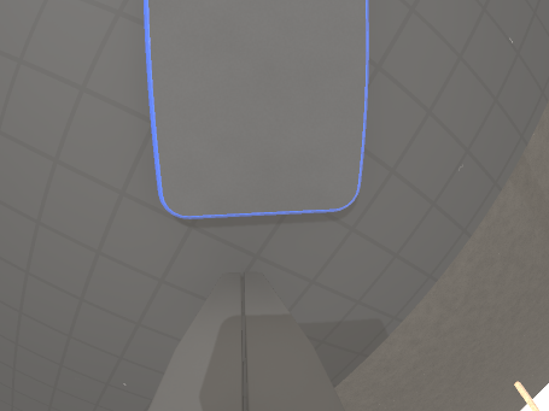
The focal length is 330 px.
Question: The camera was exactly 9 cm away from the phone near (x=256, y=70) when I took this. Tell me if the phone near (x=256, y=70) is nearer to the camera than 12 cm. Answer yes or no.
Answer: yes

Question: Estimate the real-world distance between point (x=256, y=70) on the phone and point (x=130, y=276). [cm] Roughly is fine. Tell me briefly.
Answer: 9 cm

